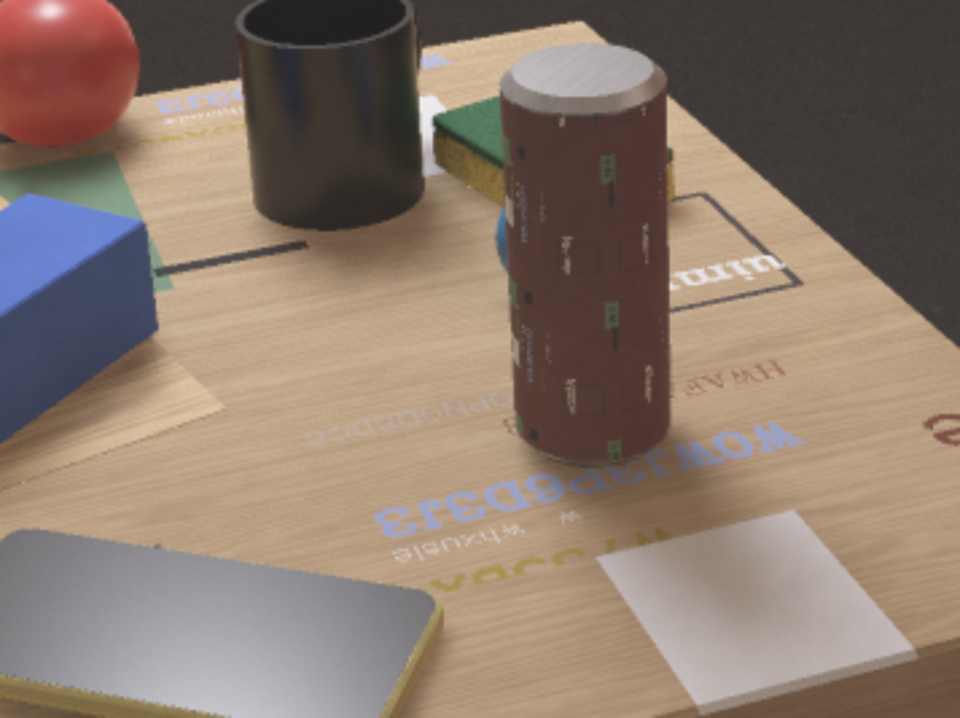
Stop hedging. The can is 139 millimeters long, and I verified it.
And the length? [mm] 139 millimeters
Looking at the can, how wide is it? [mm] 51 millimeters
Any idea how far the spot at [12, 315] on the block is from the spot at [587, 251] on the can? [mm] 205 millimeters
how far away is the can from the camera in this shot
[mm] 655 millimeters
